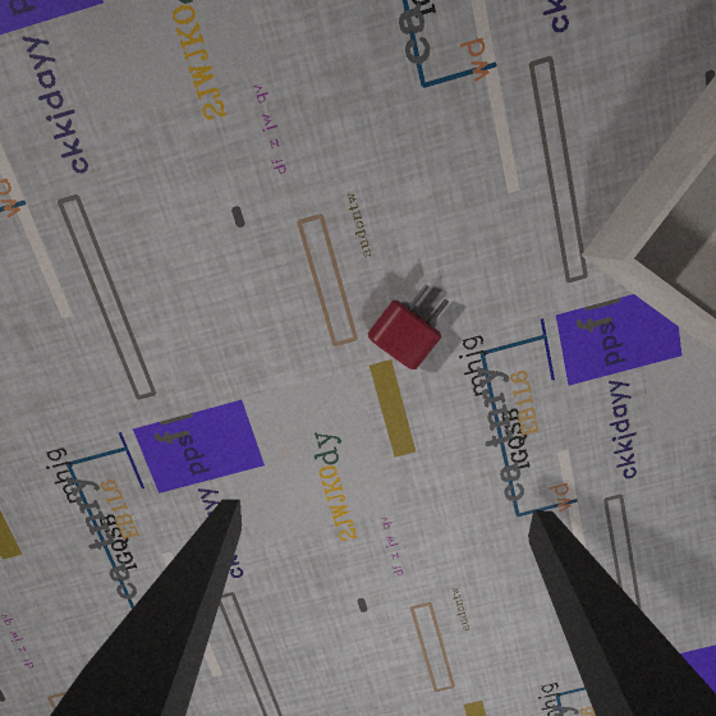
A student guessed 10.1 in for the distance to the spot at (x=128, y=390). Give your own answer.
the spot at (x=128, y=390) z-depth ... 11 in
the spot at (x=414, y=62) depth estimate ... 9.6 in
